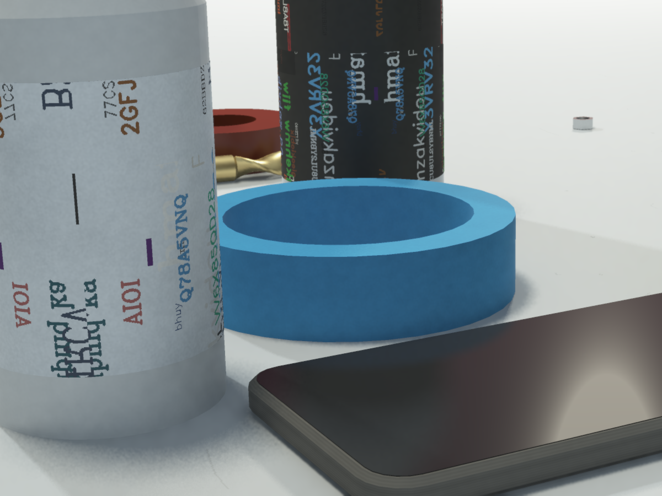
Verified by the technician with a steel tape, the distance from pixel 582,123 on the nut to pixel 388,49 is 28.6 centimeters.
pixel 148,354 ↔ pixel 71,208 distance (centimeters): 4.9
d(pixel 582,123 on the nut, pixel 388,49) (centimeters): 28.6
